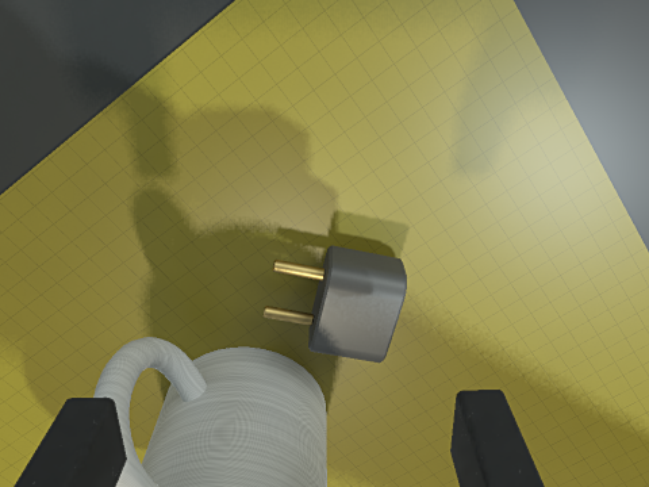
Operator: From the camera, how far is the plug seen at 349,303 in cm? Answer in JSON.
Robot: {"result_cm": 19}
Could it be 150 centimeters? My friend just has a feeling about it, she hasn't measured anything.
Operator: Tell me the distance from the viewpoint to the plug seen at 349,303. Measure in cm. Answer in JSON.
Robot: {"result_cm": 19}
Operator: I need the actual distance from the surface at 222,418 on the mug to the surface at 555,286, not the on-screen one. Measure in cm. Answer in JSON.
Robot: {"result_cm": 13.1}
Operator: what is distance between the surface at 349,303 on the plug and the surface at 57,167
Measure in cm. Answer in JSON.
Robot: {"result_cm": 10.8}
